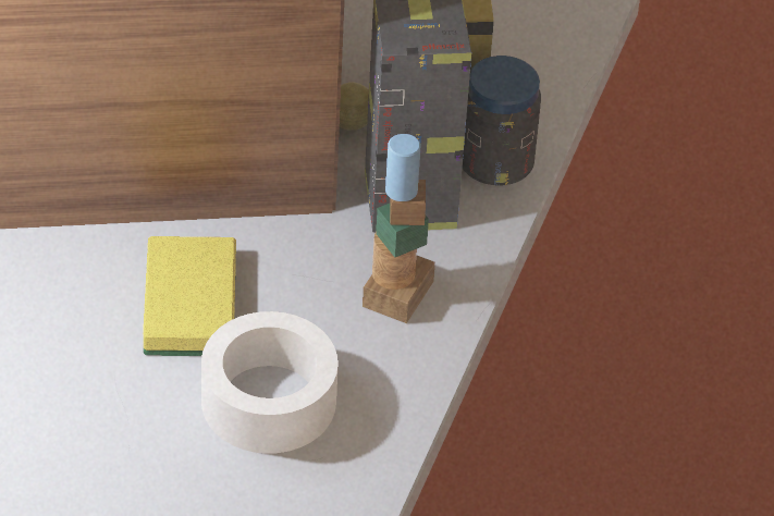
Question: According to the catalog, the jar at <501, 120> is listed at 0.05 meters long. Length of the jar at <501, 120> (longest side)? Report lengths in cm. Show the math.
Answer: Actual size = 5.0 cm, as given
So the length is 5.0 cm.
